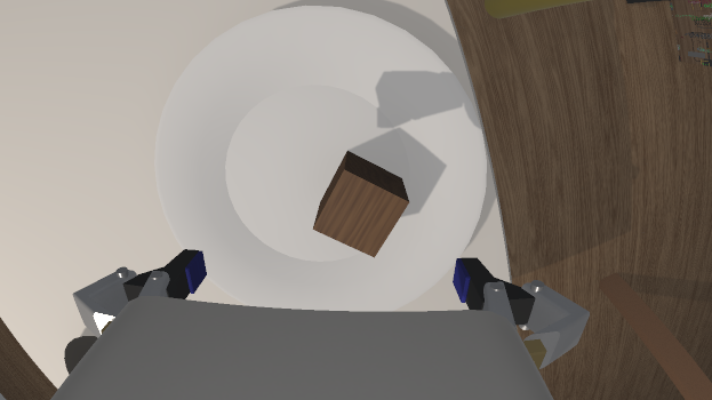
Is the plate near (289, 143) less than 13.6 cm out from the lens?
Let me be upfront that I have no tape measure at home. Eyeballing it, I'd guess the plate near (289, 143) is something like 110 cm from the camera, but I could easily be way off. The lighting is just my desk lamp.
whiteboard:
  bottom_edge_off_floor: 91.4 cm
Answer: No.
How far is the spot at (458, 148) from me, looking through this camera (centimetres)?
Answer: 19.5
